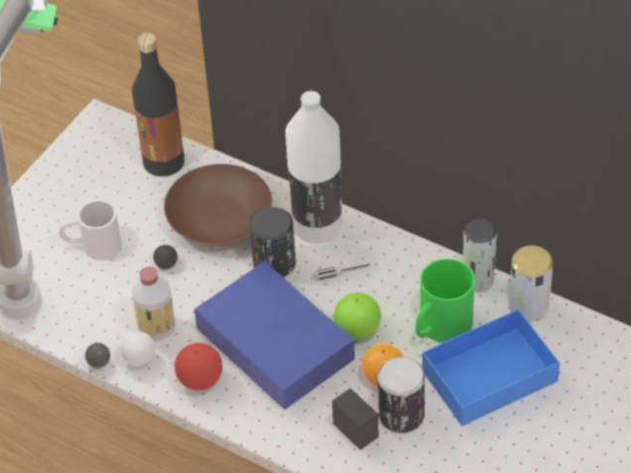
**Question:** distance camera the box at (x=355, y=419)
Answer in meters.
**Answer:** 3.09

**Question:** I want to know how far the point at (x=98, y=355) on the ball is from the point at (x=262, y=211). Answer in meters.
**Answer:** 0.37

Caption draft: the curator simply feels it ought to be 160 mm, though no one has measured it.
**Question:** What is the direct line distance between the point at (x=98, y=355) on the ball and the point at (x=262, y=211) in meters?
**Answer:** 0.37

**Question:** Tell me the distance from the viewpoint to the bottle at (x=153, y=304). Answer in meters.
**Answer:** 3.22

